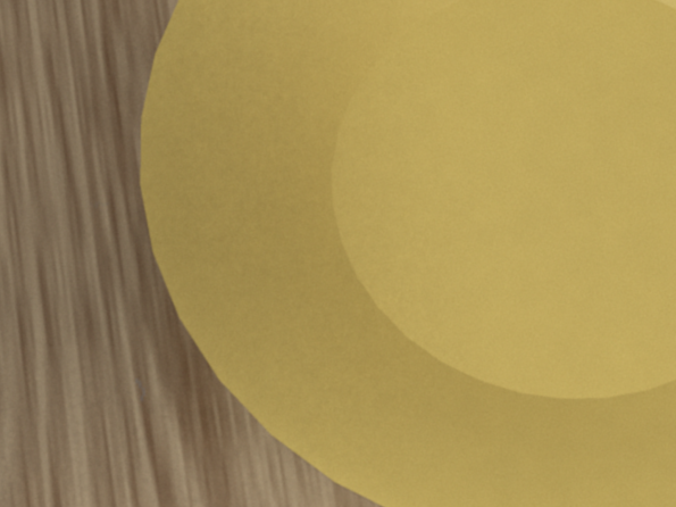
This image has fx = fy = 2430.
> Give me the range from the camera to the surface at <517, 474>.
Roughly 41 centimeters.
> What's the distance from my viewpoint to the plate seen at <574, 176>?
Roughly 44.7 centimeters.
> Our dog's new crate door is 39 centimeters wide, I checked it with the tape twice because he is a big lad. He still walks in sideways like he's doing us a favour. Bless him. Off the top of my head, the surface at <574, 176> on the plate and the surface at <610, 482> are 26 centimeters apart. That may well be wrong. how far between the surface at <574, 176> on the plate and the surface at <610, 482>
Roughly 6.5 centimeters.
